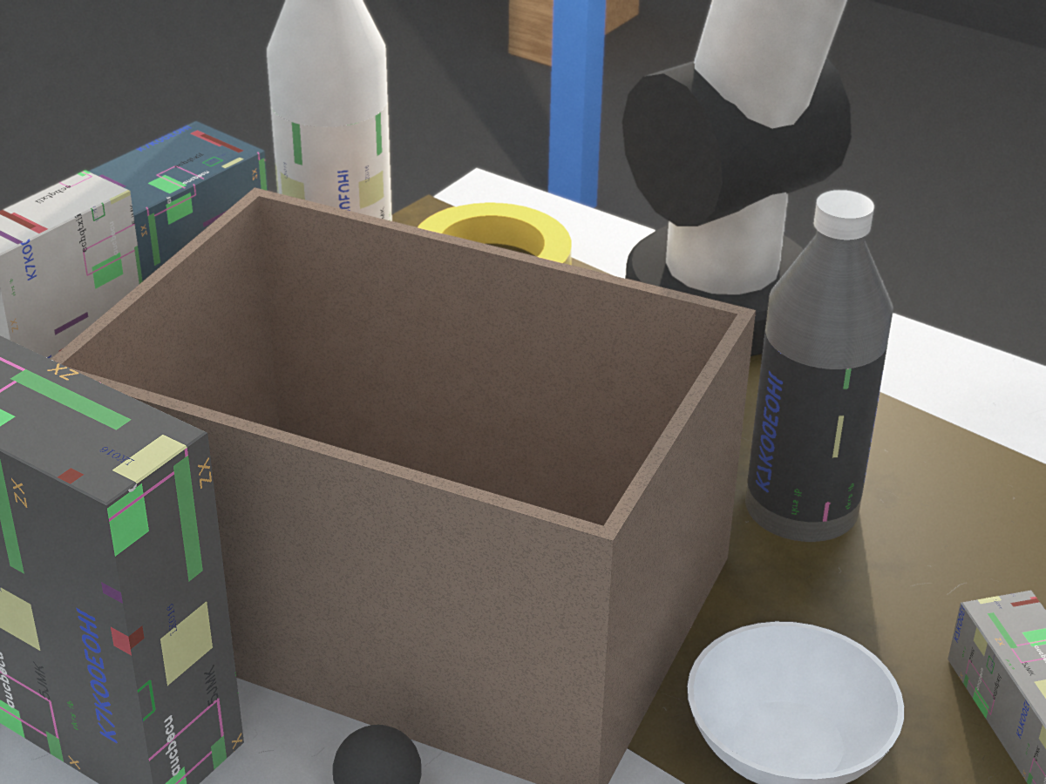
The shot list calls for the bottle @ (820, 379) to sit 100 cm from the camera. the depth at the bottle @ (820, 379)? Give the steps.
Actual span ≈ 6.7 cm
Edge pixels: (762, 355), (882, 375)
Span in pixels = √((882 - 762)² + (375 - 355)²) = 122 px
Focal length ≈ 1700 px
Depth = focal length × actual span / span in pixels = 1700 × 6.7 / 122 = 93.4 cm
